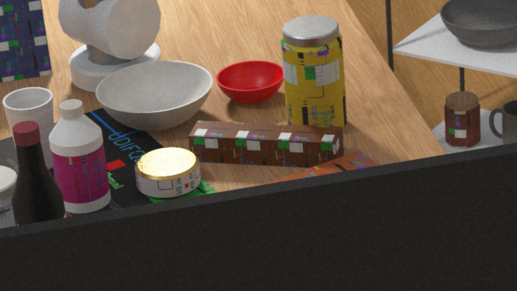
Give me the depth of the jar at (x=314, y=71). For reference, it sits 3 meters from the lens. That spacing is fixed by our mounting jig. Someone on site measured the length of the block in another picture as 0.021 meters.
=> 3 meters
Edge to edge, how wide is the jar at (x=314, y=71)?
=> 0.11 meters
